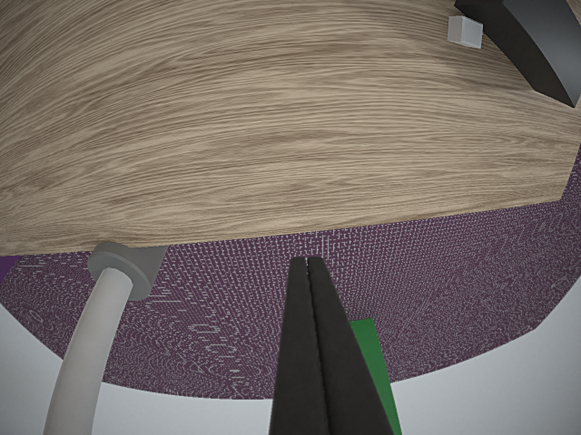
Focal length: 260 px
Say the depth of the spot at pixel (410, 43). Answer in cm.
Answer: Around 15.4 cm.
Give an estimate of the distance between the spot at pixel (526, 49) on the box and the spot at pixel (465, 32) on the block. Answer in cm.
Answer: Around 5.5 cm.
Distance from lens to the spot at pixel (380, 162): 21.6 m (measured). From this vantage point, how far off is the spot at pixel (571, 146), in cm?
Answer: Around 20 cm.
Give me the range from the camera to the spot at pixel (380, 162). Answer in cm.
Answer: I think there's been a mix-up: it looks like 21.6 cm, not 21.6 m.
